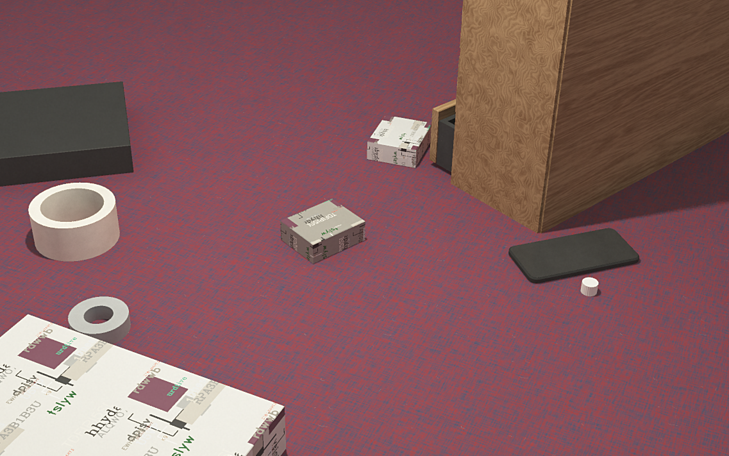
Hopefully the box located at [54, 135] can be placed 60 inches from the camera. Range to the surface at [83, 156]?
The distance between the lens and the surface at [83, 156] is 55.5 inches.
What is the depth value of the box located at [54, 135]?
The box located at [54, 135] is at a depth of 56.5 inches.
